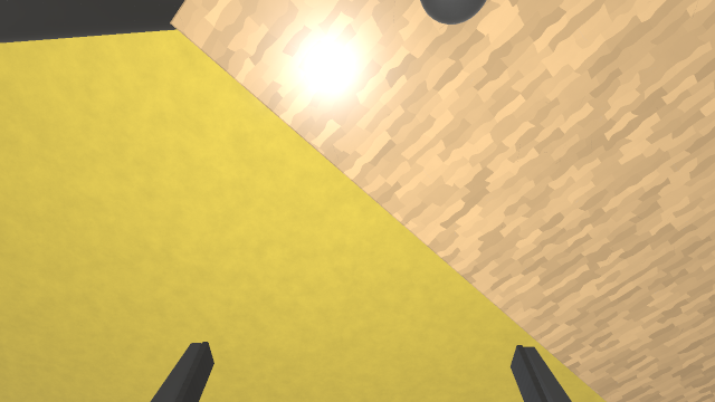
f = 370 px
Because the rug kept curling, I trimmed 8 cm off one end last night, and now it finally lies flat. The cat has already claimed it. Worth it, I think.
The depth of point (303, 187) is 120 cm.
